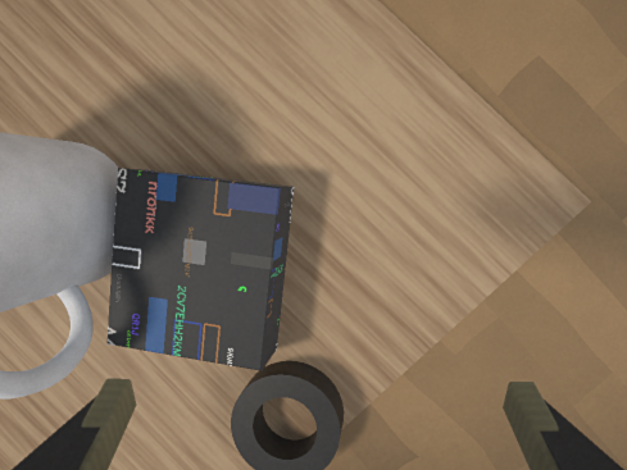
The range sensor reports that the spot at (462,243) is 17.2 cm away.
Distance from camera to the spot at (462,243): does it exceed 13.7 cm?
yes
